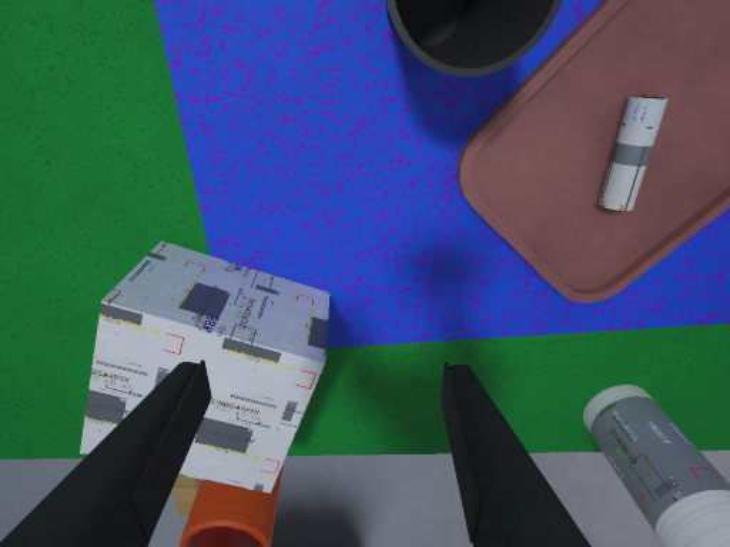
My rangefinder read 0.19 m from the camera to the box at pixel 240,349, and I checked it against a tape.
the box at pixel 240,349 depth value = 0.19 m.
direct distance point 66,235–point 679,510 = 0.349 m.
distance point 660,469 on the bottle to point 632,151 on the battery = 0.173 m.
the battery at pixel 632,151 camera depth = 0.208 m.
